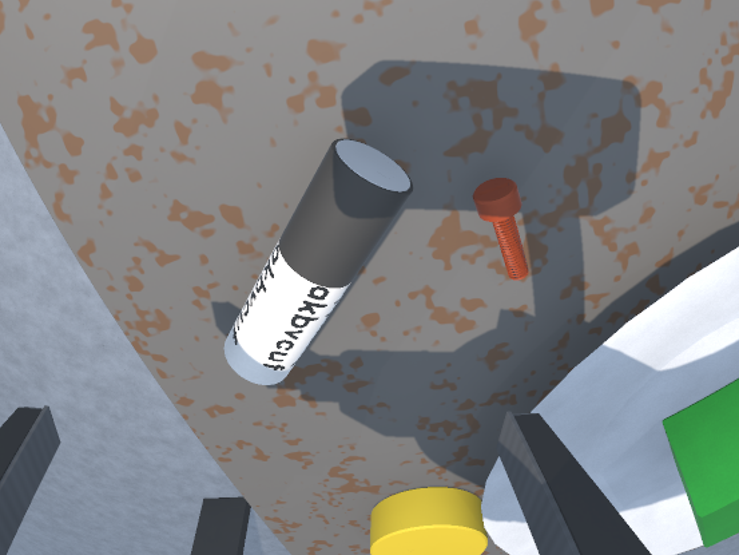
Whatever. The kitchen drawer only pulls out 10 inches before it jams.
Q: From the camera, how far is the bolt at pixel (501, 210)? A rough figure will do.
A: 5 inches.
